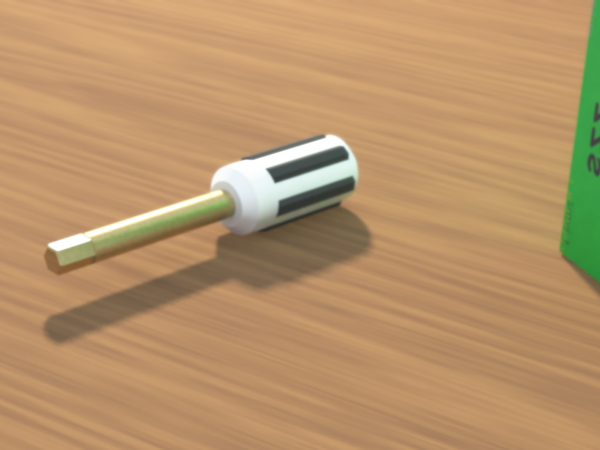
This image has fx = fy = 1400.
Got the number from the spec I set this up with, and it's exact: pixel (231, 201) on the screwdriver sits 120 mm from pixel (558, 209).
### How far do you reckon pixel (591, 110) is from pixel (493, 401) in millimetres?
In the real scene, pixel (591, 110) and pixel (493, 401) are separated by 108 mm, point to point.

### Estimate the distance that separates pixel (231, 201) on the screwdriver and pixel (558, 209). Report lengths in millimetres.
A string stretched from pixel (231, 201) on the screwdriver to pixel (558, 209) would measure 120 mm.

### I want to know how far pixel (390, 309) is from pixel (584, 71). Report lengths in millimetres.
The segment joining pixel (390, 309) and pixel (584, 71) has a length of 95 mm.

